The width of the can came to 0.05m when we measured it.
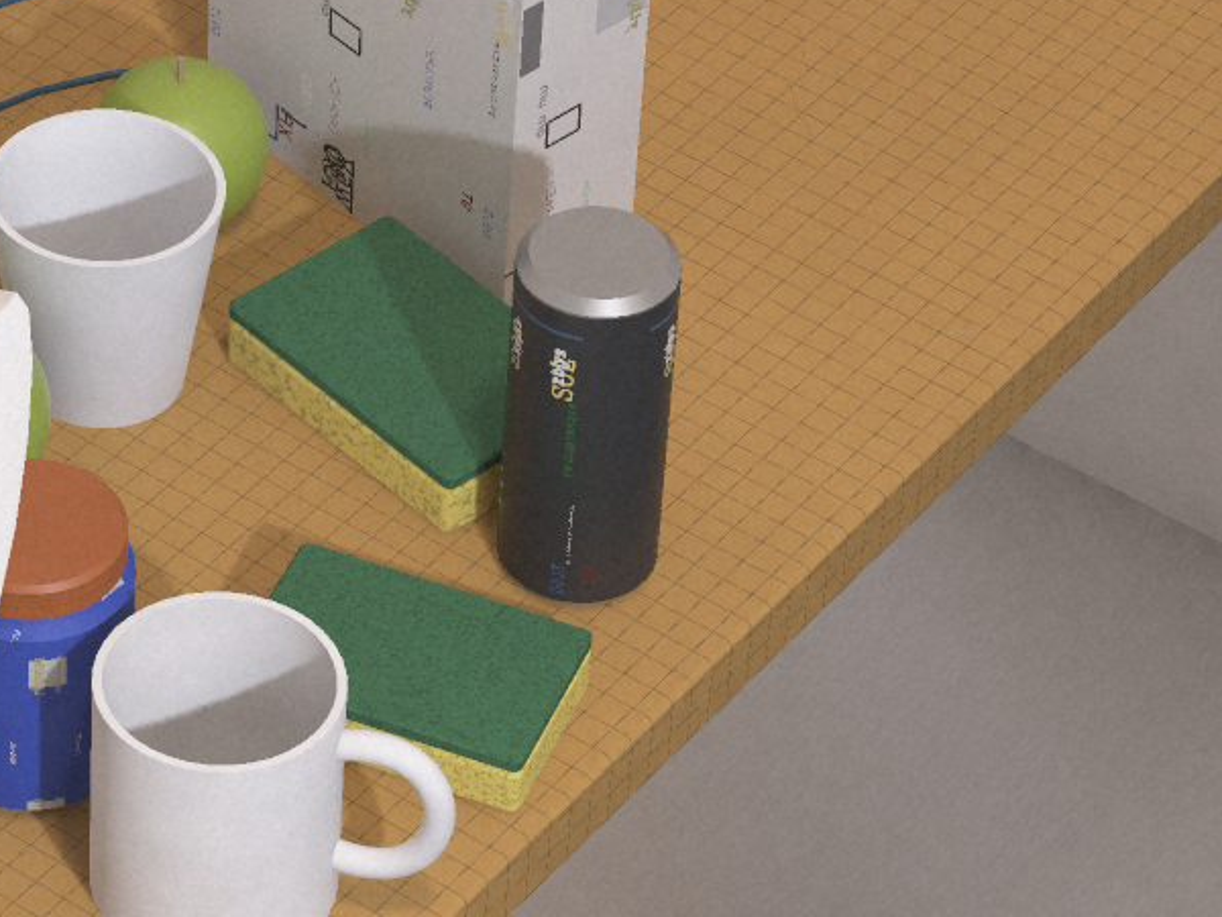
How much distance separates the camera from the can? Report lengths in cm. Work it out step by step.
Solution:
Actual size ≈ 5.0 cm (your figure)
Endpoints: (505, 400), (668, 410)
Size in pixels = √((668 - 505)² + (410 - 400)²) = 163 px
Focal length ≈ 7030 px
Distance from the camera = focal length · actual size / size in pixels = 7030 · 5.0 / 163 = 215.6 cm
